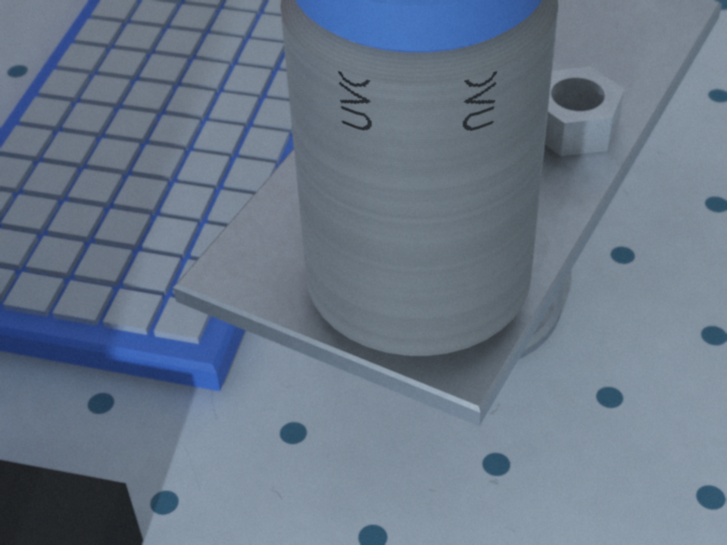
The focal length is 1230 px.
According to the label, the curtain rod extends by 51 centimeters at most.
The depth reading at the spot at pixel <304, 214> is 31 centimeters.
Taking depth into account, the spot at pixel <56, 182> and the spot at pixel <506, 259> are 23 centimeters apart.
